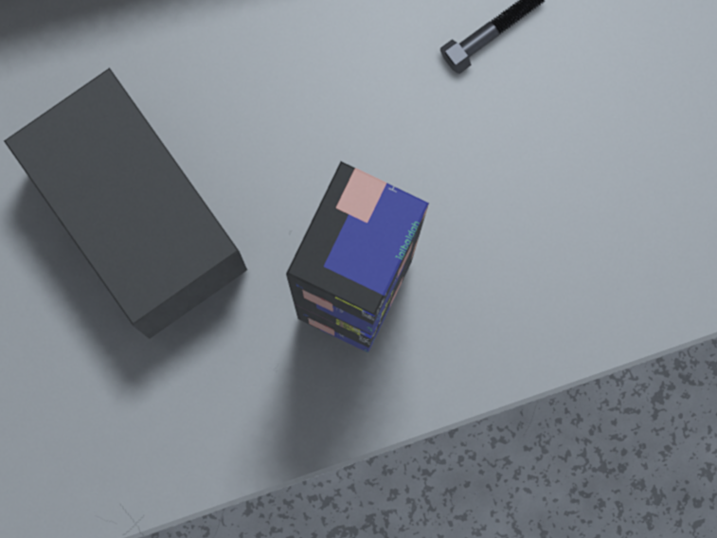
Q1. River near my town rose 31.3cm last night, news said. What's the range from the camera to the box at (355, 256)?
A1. 74.9cm

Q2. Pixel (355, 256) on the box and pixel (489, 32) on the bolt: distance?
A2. 23cm

